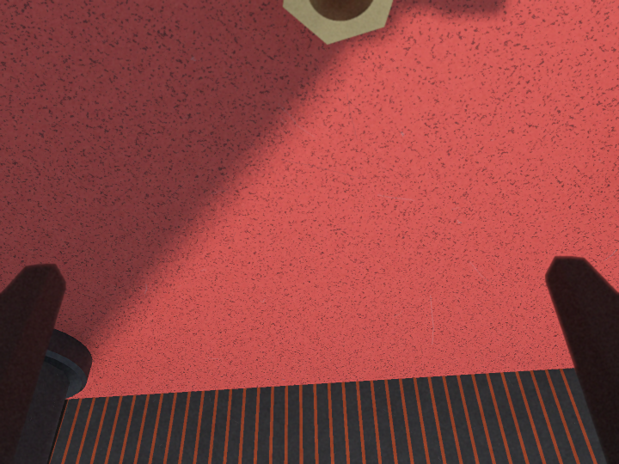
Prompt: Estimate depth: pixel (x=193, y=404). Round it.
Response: roughly 75 centimeters

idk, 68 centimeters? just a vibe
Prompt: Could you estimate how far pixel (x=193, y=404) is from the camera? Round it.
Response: roughly 75 centimeters

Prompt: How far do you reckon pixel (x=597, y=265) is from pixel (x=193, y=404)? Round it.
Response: roughly 58 centimeters

